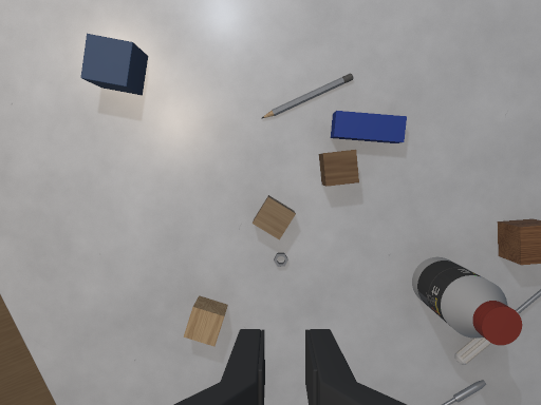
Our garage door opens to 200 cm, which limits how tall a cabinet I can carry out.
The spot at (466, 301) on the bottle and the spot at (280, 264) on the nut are 17 cm apart.
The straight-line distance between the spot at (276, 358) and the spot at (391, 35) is 35 cm.
